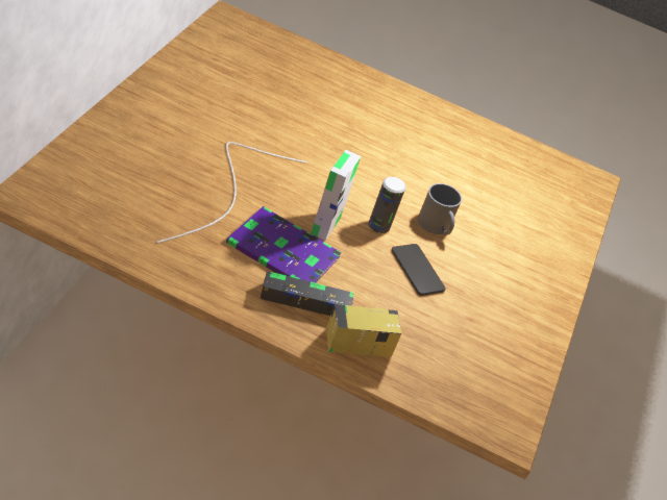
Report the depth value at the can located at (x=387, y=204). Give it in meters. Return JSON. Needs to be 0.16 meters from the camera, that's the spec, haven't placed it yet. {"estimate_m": 2.19}
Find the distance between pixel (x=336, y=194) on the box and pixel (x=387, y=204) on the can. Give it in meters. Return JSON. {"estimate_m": 0.14}
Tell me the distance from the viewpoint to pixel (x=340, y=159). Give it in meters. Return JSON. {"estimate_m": 2.1}
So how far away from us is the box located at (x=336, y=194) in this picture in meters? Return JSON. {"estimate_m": 2.1}
